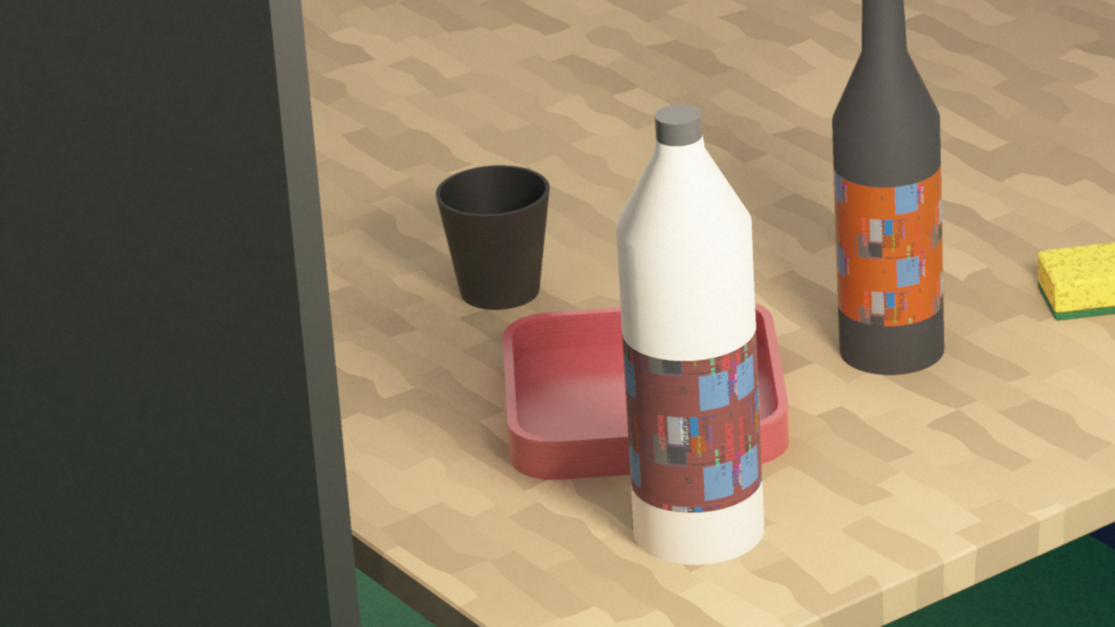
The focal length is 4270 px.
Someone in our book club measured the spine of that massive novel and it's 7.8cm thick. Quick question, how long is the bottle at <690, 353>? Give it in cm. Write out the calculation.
Depth ≈ 278.8 cm
Edges: (678, 104), (698, 564)
Apparent size = sqrt((698 - 678)^2 + (564 - 104)^2) = 460 px
Real size = depth * apparent size / focal length = 278.8 * 460 / 4270 = 30.0 cm
